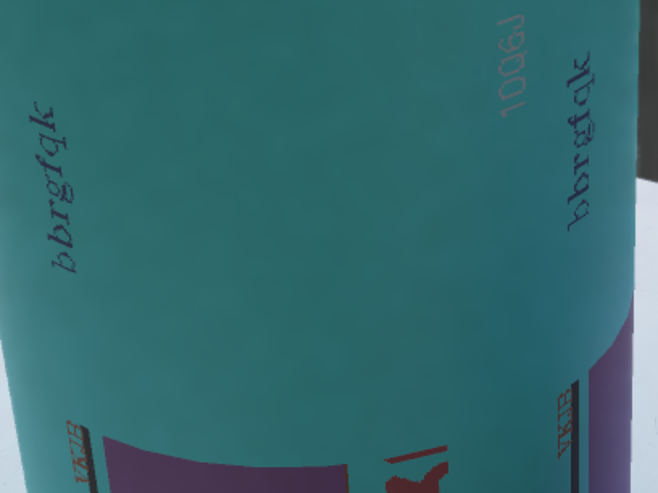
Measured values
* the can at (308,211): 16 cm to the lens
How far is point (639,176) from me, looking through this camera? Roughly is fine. ~177 cm
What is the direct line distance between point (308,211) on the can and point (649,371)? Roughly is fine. ~11 cm
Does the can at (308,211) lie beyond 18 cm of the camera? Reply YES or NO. NO
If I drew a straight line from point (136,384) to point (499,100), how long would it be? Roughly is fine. ~4 cm
